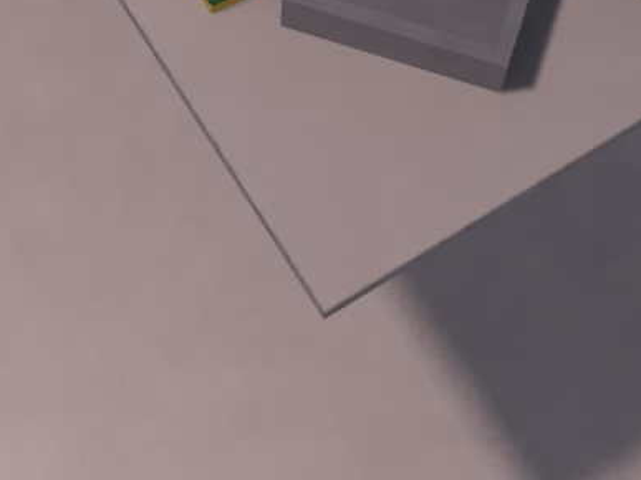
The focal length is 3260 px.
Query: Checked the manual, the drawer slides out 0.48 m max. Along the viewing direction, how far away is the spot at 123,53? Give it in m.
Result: 3.77 m
